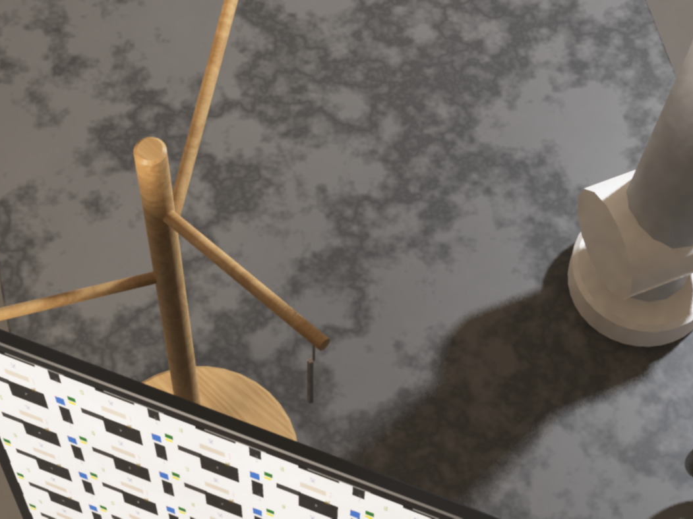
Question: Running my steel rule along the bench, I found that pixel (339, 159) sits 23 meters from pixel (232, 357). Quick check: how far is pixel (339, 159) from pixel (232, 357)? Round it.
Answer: That 23 meters doesn't fit this picture. I'd estimate 0.2 meters.

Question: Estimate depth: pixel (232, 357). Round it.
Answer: 1.4 meters

